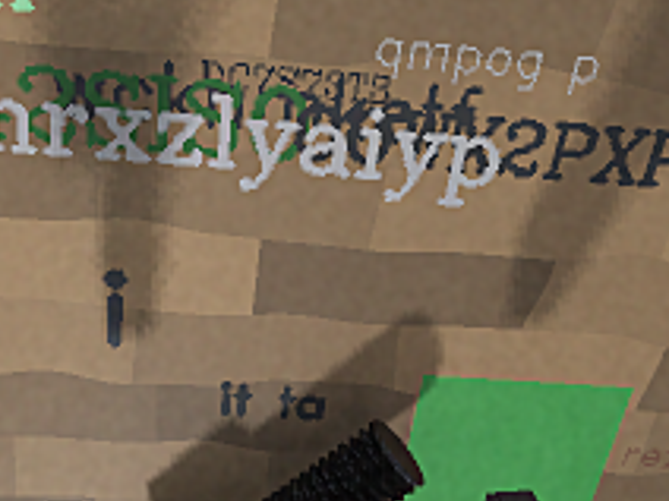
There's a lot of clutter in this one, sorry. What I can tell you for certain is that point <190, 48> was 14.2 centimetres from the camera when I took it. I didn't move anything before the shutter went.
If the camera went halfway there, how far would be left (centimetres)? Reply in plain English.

Going by the figure you gave, it's 7.1 centimetres.

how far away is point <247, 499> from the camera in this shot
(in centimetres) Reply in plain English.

Depth: 18.3 centimetres.

